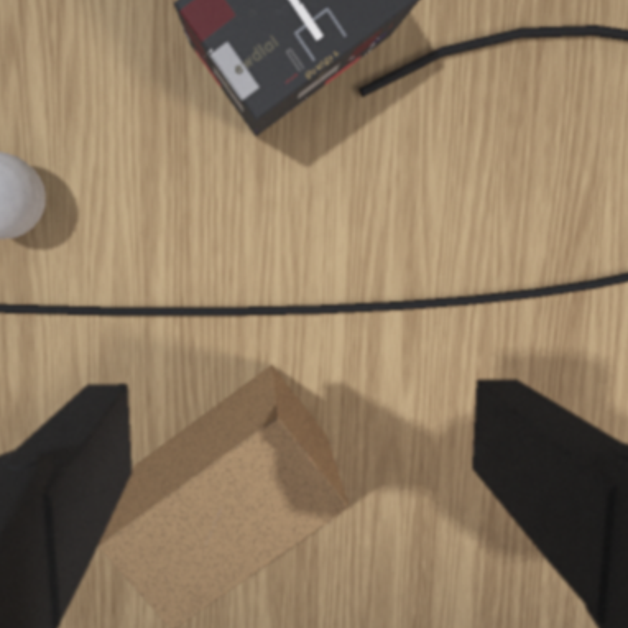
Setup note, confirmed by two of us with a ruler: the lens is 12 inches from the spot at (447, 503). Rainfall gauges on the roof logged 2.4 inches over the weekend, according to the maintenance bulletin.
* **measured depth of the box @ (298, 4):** 7.8 inches.
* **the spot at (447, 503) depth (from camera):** 12 inches.
